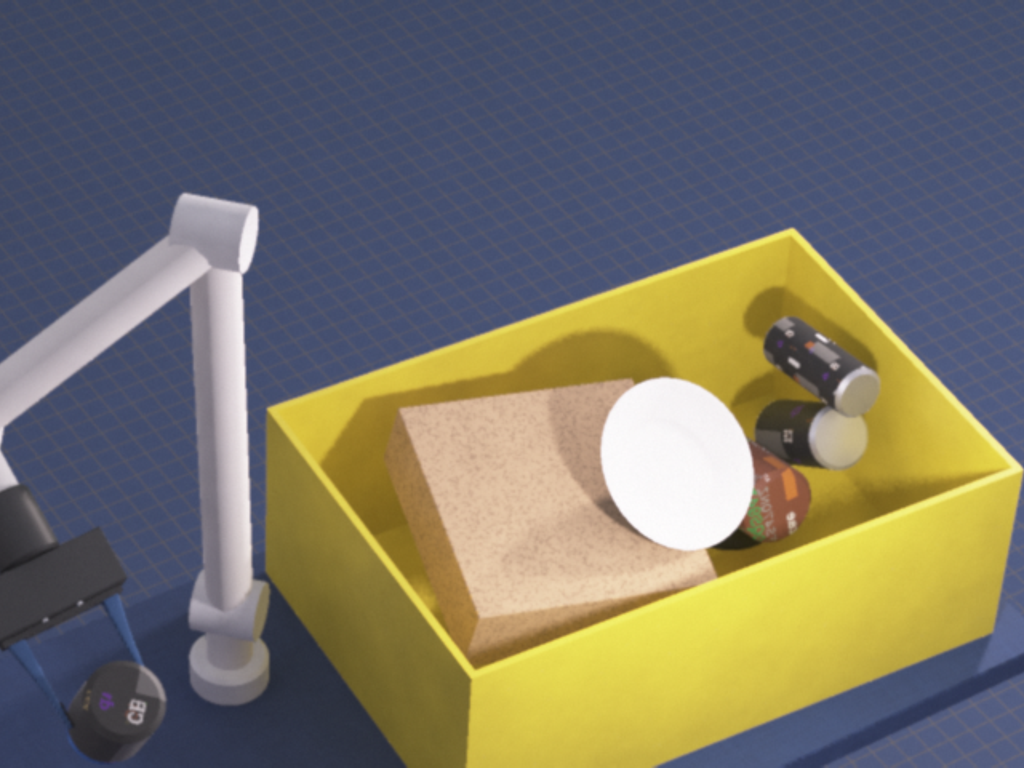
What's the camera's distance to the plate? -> The distance from the camera to the plate is 3.7 metres.
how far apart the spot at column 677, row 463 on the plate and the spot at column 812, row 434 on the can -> The Euclidean distance from the spot at column 677, row 463 on the plate to the spot at column 812, row 434 on the can measures 0.17 metres.
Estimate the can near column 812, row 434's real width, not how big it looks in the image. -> The span of the can near column 812, row 434 from edge to edge is 0.06 metres.
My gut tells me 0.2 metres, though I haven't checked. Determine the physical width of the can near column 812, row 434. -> In reality, the can near column 812, row 434 is 0.06 metres wide.
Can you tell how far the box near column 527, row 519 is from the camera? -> The box near column 527, row 519 is at a depth of 3.65 metres.
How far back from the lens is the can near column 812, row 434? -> The can near column 812, row 434 has a depth from the camera of 3.79 metres.
